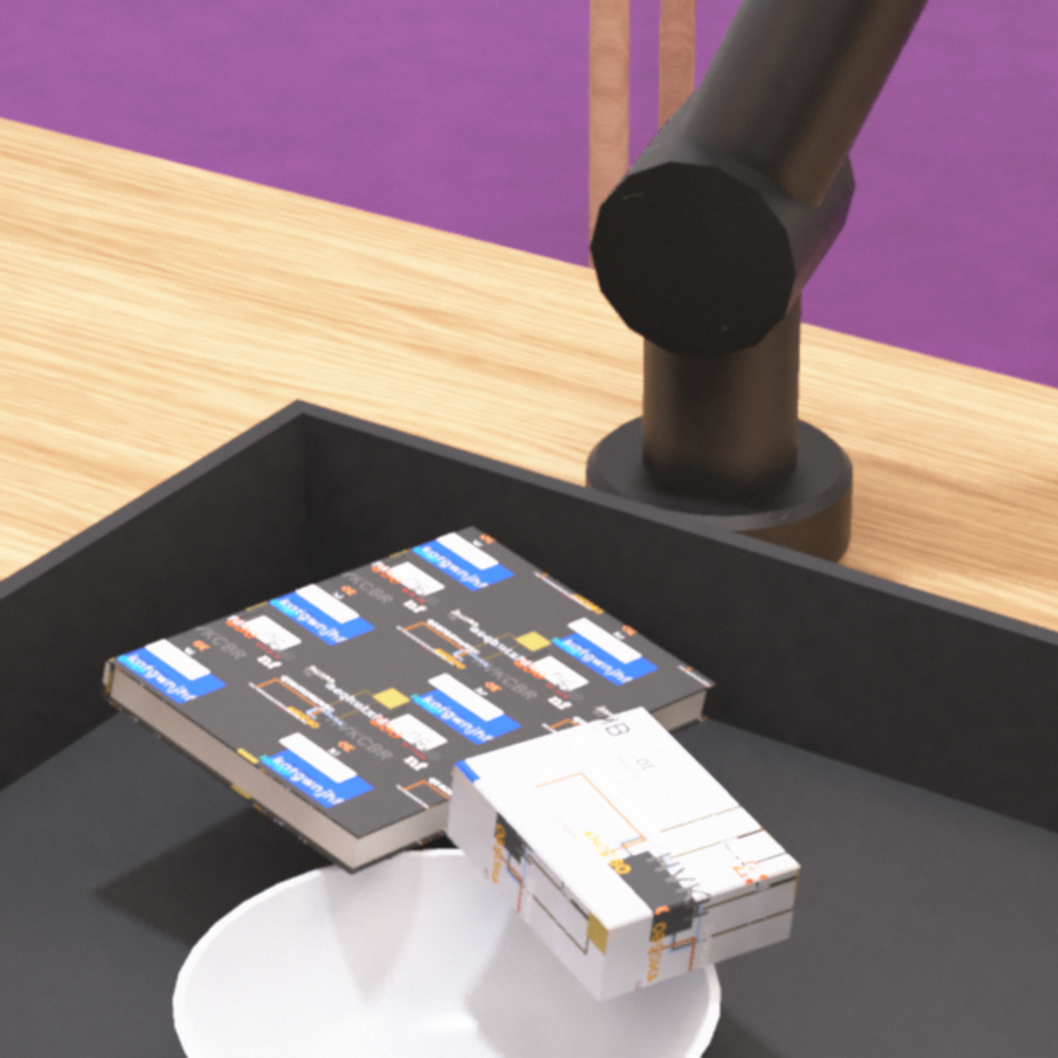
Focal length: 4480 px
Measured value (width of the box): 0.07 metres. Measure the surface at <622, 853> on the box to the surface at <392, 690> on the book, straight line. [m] 0.11
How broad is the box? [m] 0.07
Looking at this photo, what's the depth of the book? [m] 1.09
